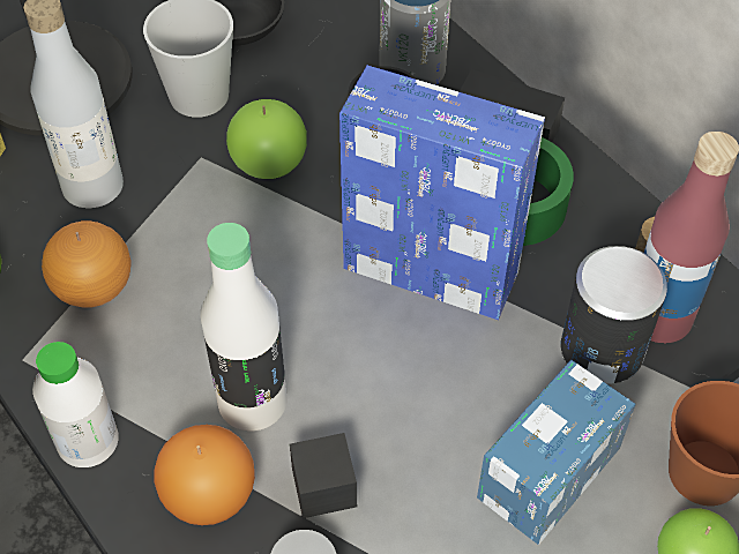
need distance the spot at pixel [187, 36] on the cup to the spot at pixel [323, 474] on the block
Just about 51.1 cm.
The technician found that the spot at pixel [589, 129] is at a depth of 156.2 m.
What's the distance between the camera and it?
It looks closer to 156.2 cm, so I'd double-check that 156.2 m.
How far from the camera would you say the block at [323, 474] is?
Approximately 98.2 cm.
